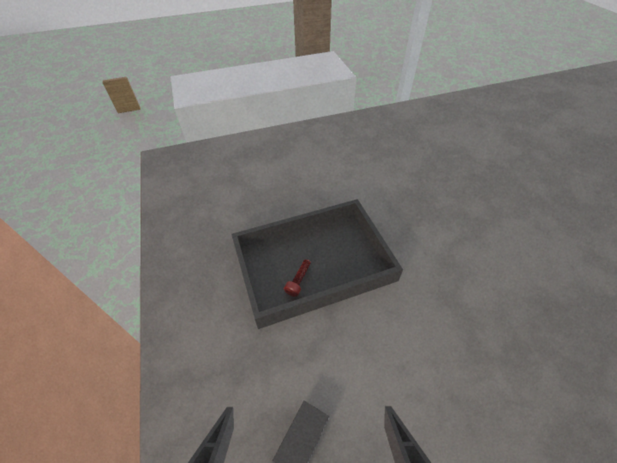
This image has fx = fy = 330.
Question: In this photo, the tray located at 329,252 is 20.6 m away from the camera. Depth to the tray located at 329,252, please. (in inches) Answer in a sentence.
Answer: It looks closer to 20.6 in, so I'd double-check that 20.6 m.

